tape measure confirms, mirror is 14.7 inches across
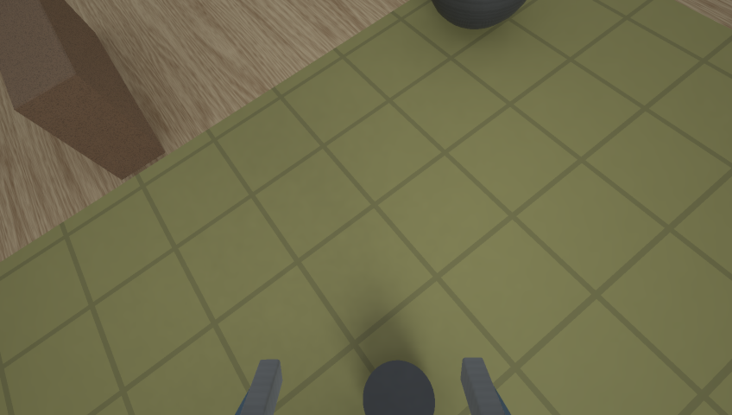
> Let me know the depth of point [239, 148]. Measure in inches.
8.8
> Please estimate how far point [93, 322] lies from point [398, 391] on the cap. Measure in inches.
6.4
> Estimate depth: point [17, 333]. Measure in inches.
7.5
